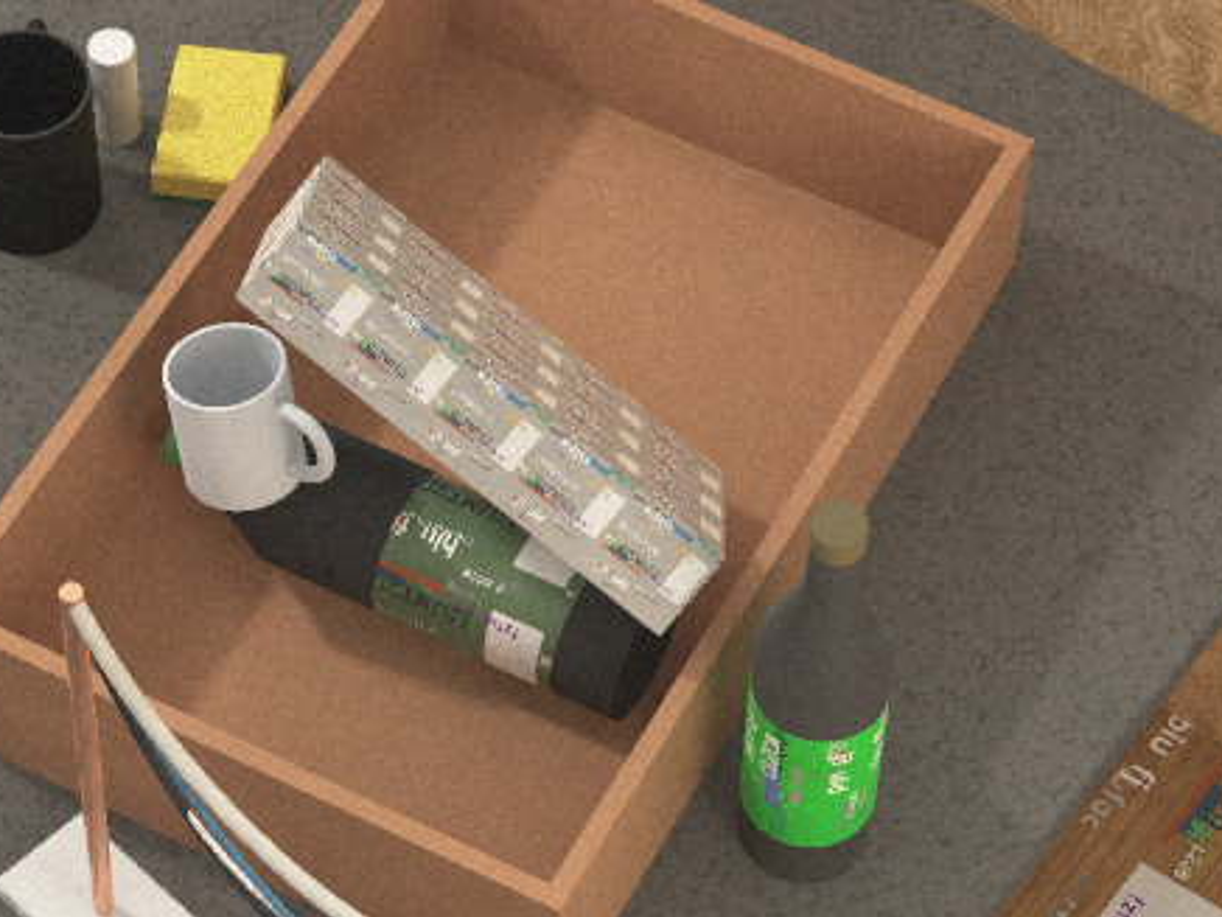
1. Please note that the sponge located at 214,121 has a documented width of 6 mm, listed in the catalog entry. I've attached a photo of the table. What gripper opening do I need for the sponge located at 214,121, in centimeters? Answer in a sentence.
I think there's been a mix-up: it looks like 6 cm, not 6 mm.
